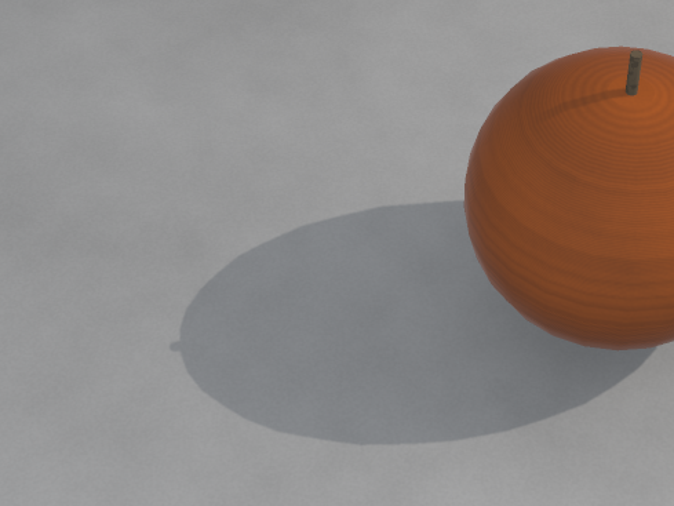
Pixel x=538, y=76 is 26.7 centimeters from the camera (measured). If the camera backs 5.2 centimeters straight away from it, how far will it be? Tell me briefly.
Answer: That comes to 31.9 centimeters.
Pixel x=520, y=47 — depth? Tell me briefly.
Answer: 33.9 centimeters.
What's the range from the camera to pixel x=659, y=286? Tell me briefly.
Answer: Depth: 25.4 centimeters.
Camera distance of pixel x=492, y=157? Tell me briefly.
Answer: The depth is 26.3 centimeters.
